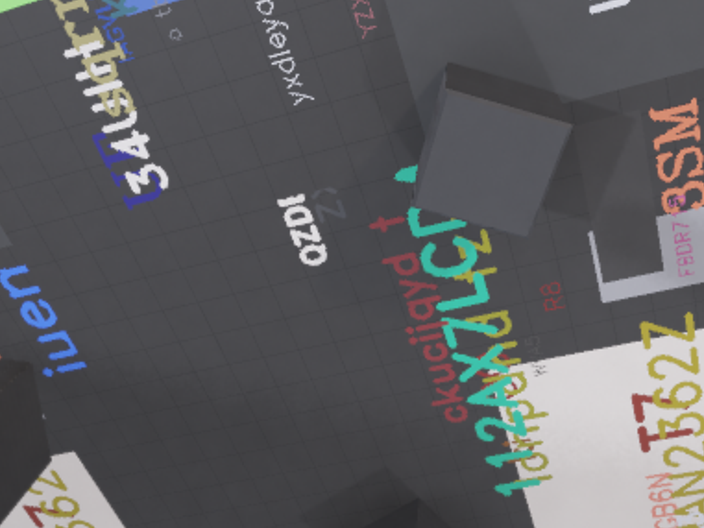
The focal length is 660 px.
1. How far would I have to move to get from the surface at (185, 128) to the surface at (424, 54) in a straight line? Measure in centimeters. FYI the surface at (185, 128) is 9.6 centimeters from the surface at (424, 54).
9.6 centimeters
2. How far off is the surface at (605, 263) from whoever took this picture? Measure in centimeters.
~26.1 centimeters
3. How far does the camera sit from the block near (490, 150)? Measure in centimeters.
~20.3 centimeters
